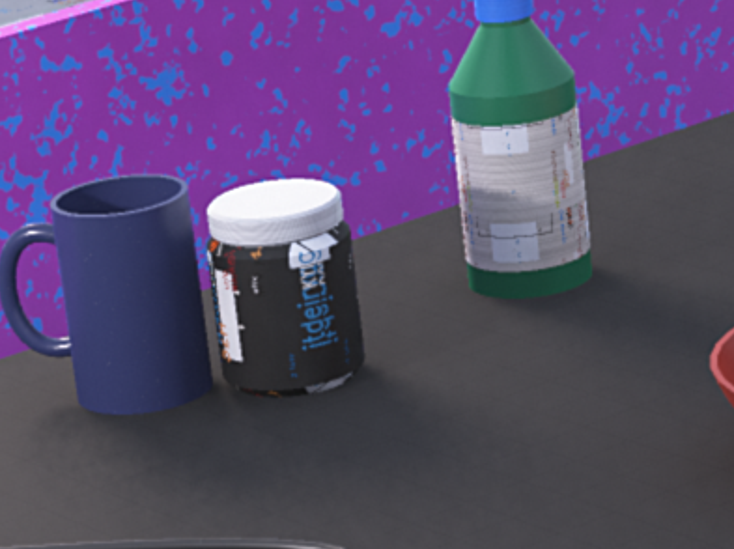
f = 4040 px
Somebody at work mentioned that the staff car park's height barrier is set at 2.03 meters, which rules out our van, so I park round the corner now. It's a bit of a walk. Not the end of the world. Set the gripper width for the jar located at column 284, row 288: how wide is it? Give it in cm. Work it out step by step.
Distance from the camera ≈ 201.7 cm
Edge pixels: (214, 297), (355, 279)
Span in pixels = √((355 - 214)² + (297 - 279)²) = 142 px
Real span = distance from the camera × span in pixels / focal length = 201.7 × 142 / 4040 = 7.1 cm
